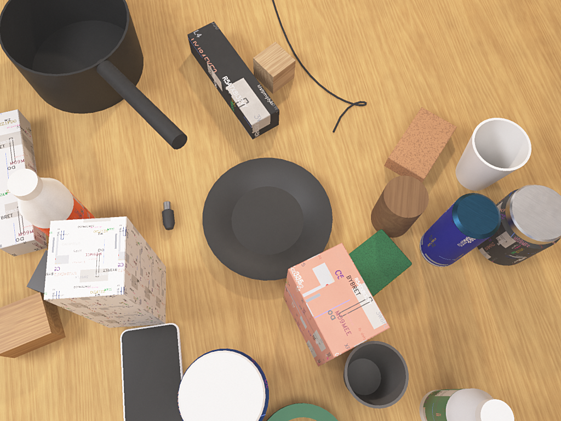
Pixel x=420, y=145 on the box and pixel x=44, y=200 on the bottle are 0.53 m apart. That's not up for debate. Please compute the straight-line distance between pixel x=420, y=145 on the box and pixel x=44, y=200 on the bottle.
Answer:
I get 0.53 m.
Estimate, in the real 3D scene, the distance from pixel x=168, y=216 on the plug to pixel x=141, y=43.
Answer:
Straight line: 0.325 m.
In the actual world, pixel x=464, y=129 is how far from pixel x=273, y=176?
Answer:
0.322 m
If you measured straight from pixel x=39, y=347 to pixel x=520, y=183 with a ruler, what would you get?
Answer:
0.743 m
